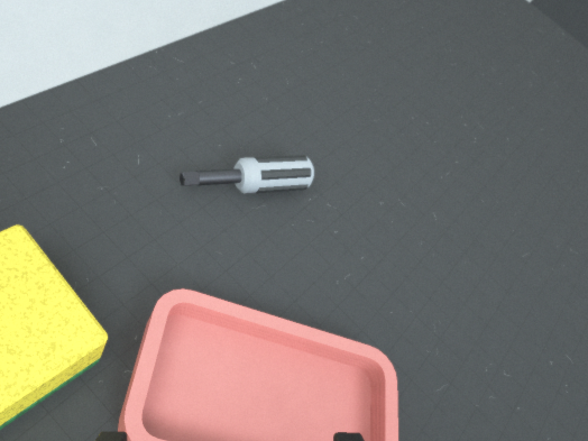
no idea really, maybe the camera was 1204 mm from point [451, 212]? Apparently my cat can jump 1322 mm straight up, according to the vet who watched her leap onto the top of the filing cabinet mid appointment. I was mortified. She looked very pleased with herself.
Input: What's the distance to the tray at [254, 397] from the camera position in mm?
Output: roughly 272 mm
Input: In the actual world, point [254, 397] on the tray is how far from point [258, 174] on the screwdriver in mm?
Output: roughly 134 mm
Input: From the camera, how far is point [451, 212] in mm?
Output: roughly 426 mm
